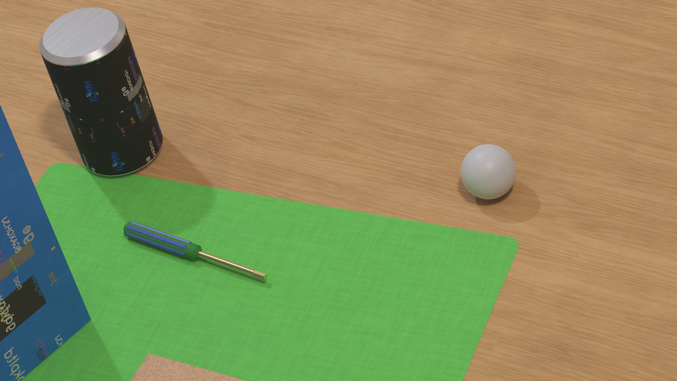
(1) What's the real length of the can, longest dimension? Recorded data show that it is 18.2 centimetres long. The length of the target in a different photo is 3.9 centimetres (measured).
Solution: 18.2 centimetres
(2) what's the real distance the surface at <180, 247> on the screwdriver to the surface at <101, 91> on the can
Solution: approximately 18 centimetres
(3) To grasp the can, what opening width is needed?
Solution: approximately 8.8 centimetres
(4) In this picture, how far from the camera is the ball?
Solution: approximately 157 centimetres
